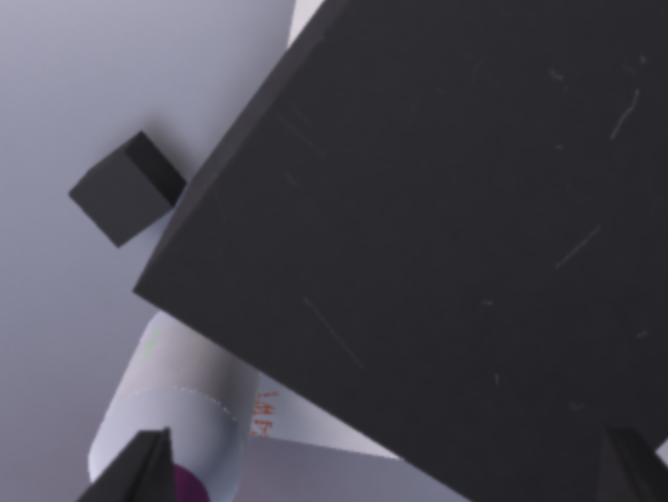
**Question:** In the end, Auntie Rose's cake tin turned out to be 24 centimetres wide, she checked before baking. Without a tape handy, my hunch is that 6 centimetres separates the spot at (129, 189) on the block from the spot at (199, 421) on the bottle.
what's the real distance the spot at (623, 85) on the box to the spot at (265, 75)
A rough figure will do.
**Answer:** Taking depth into account, the spot at (623, 85) on the box and the spot at (265, 75) are 12 centimetres apart.

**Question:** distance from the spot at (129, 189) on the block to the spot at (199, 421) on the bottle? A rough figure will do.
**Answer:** Straight-line distance, the spot at (129, 189) on the block to the spot at (199, 421) on the bottle: 7 centimetres.

